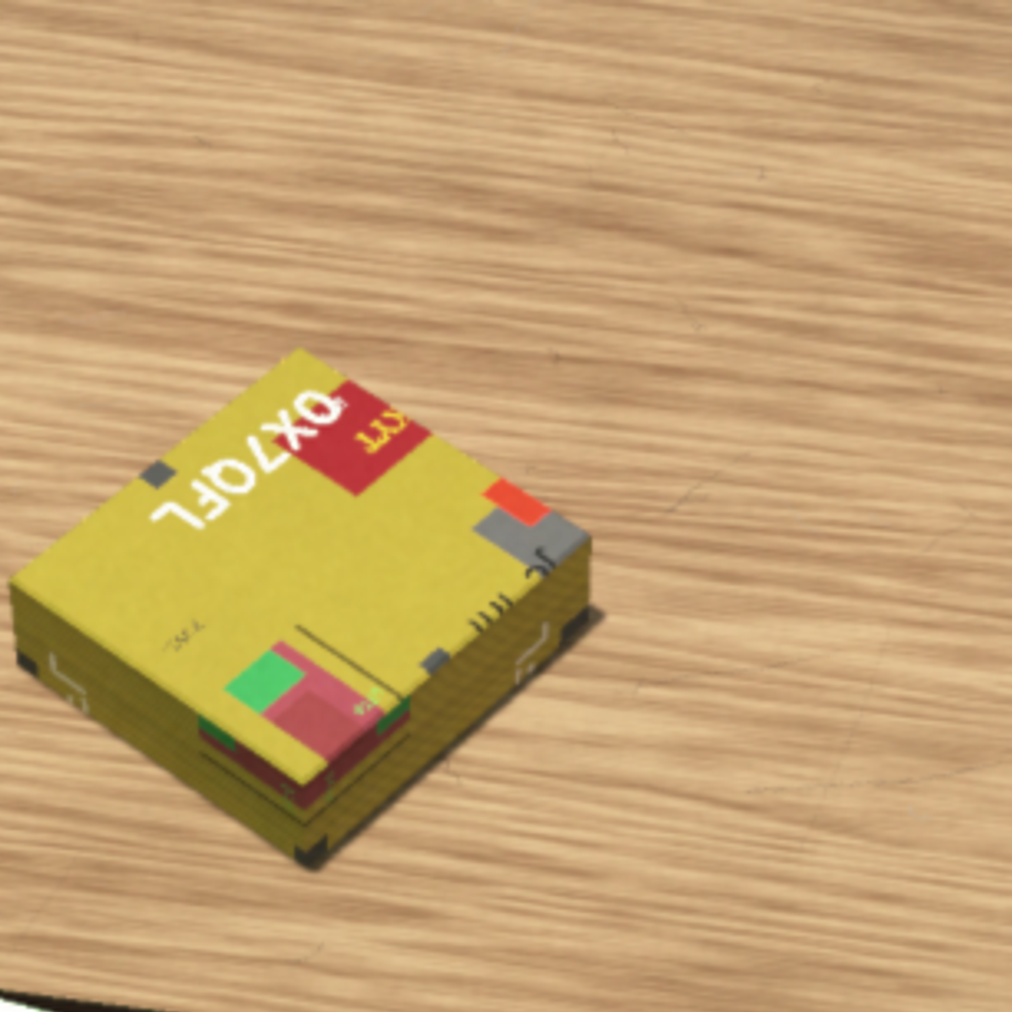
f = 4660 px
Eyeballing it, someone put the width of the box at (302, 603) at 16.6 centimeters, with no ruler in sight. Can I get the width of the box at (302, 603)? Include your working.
Depth ≈ 87.6 cm
Endpoints: (134, 744), (464, 454)
Size in pixels = √((464 - 134)² + (744 - 454)²) = 439 px
Actual size = depth · size in pixels / focal length = 87.6 · 439 / 4660 = 8.3 cm
